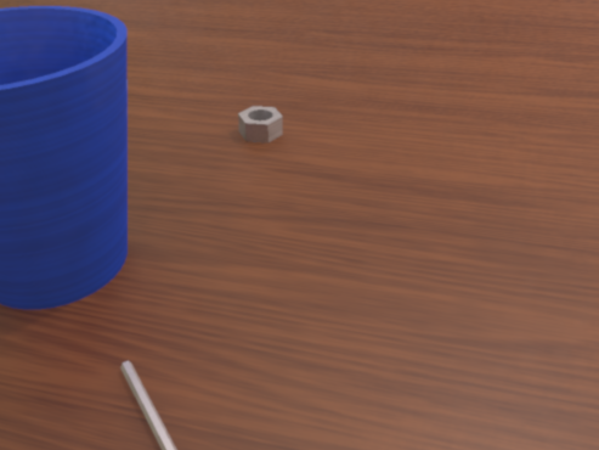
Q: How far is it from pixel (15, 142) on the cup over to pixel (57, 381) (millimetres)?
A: around 69 mm
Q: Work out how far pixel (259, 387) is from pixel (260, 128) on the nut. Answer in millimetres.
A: around 144 mm
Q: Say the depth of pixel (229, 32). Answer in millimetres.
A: around 416 mm
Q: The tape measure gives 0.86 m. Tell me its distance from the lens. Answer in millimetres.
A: 860 mm
